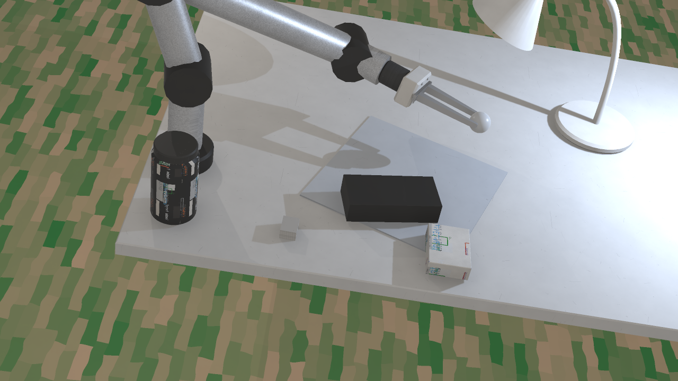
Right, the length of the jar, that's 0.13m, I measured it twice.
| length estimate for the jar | 0.13m |
